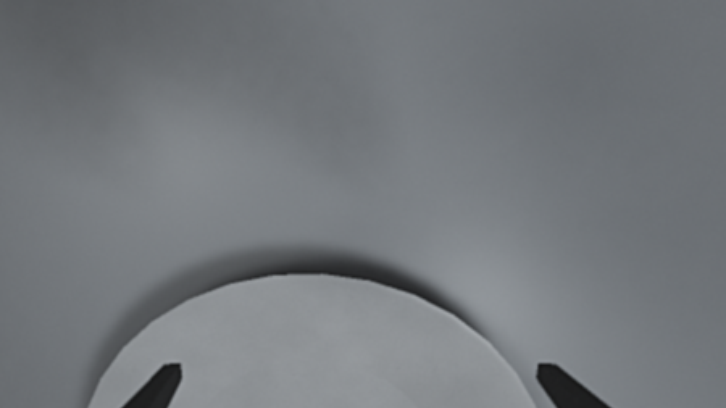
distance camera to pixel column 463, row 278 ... 18.6 centimetres
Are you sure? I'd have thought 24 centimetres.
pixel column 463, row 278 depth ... 18.6 centimetres
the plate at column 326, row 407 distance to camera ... 19.1 centimetres
